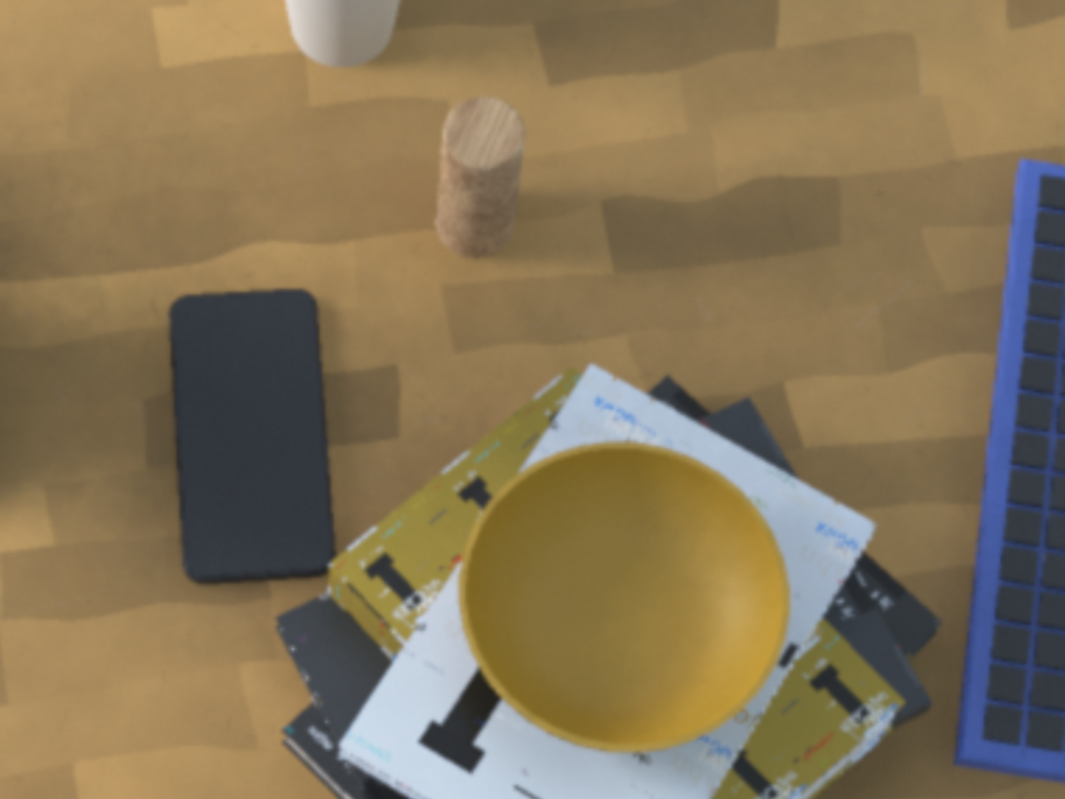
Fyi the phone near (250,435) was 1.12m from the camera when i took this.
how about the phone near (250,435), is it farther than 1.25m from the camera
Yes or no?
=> No.
